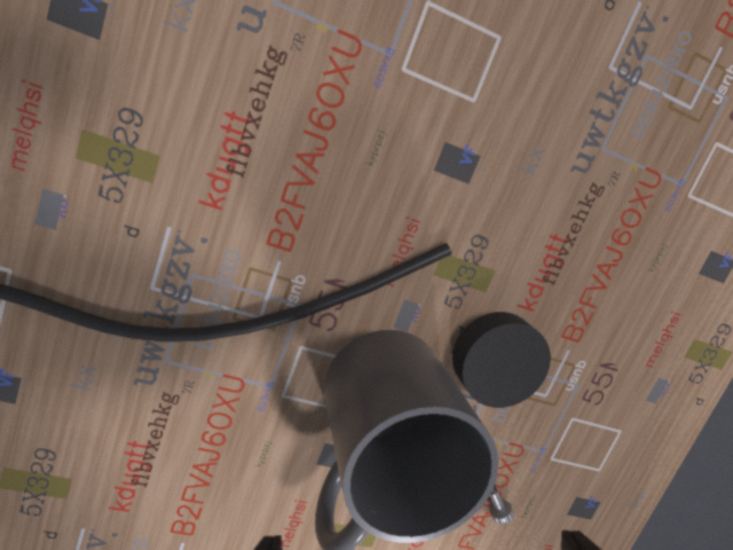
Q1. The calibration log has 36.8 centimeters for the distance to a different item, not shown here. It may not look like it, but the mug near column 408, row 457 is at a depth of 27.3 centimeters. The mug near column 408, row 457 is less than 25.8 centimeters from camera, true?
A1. no

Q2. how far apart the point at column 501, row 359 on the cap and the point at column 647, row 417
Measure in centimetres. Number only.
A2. 13

